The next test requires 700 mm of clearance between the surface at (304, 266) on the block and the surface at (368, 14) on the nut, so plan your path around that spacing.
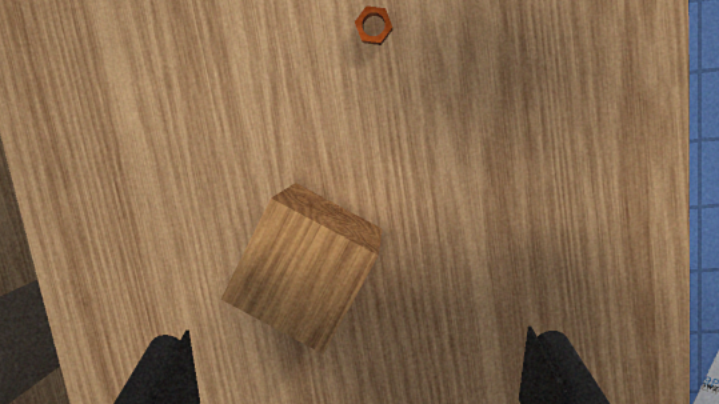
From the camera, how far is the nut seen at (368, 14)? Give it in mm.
approximately 190 mm

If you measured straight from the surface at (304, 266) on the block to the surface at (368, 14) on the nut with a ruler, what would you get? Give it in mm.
approximately 98 mm

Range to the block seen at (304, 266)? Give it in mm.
approximately 172 mm

